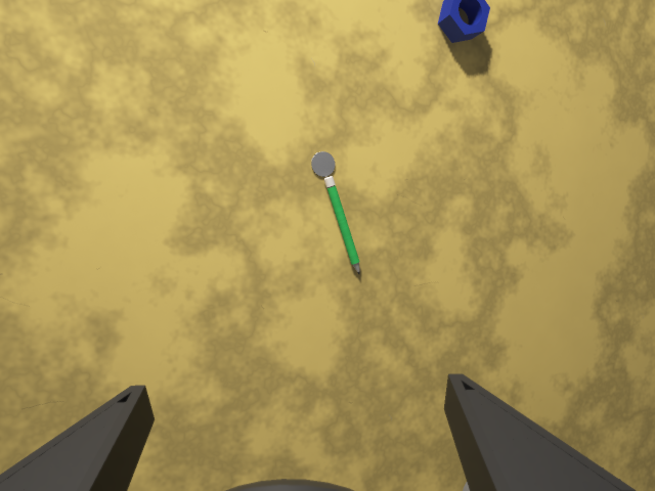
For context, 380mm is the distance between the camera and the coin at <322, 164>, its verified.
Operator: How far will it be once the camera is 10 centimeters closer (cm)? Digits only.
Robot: 28
